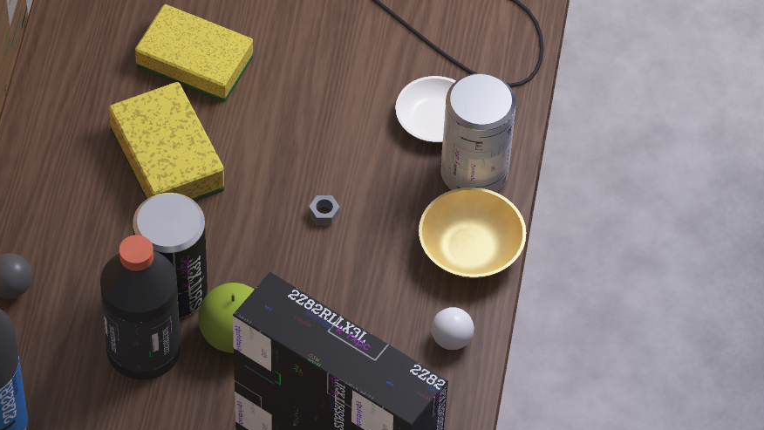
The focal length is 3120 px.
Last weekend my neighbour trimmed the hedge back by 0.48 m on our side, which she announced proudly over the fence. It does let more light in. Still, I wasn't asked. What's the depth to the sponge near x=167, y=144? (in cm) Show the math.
True size ≈ 11.9 cm
Edges: (140, 95), (193, 199)
Size in pixels = sqrt((193 - 140)^2 + (199 - 95)^2) = 117 px
Depth = focal length * true size / size in pixels = 3120 * 11.9 / 117 = 317.3 cm
